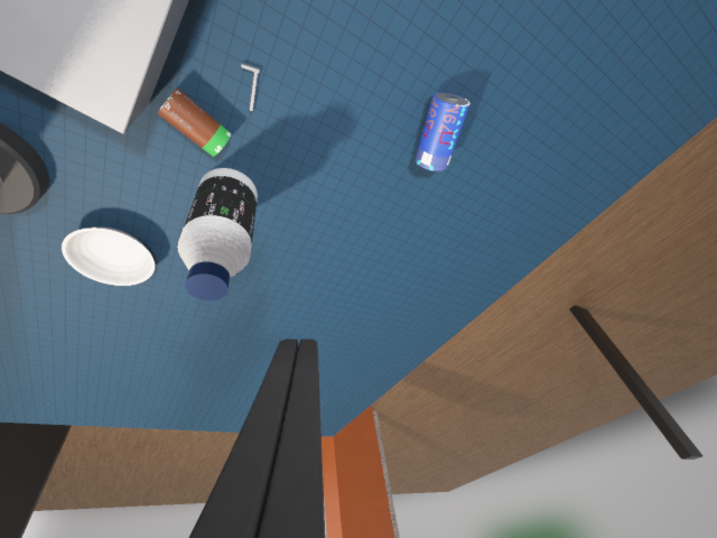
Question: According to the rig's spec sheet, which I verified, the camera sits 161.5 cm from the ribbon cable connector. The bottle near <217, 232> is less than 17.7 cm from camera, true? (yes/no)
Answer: no

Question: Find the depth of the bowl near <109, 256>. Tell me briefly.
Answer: Depth: 37 cm.

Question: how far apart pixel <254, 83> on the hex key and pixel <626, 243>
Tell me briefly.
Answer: I'd say 184.9 cm.

